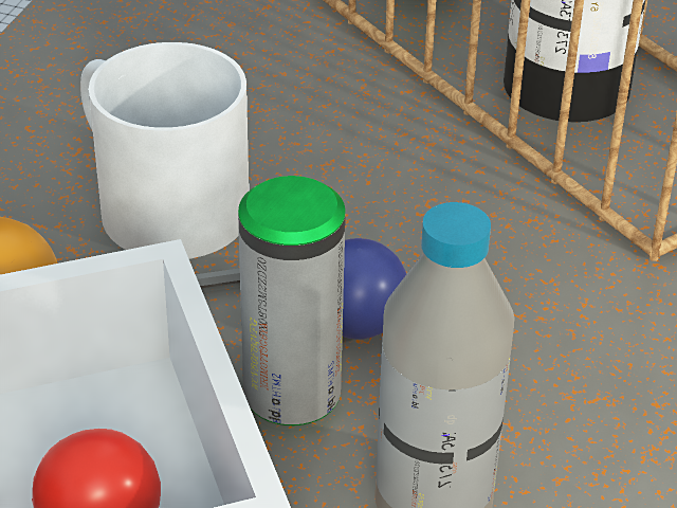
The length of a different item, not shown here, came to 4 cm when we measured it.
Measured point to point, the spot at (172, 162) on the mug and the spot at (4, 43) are 28.4 cm apart.
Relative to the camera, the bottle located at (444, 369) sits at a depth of 71.5 cm.
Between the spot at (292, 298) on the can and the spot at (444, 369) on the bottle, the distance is 10.6 cm.
